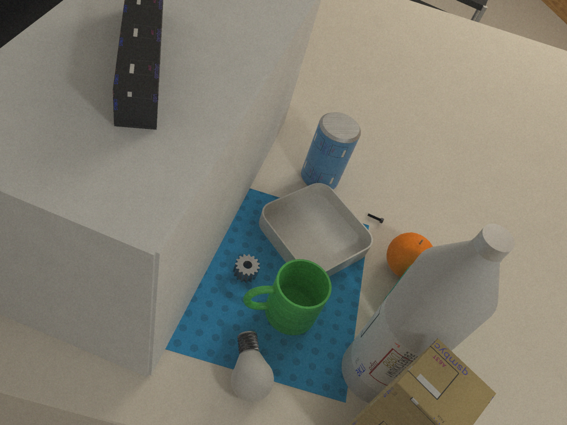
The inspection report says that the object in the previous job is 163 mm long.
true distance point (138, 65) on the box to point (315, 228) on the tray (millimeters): 410
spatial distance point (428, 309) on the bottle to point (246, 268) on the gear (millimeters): 296
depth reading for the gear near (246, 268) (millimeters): 724
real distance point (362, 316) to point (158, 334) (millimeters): 305
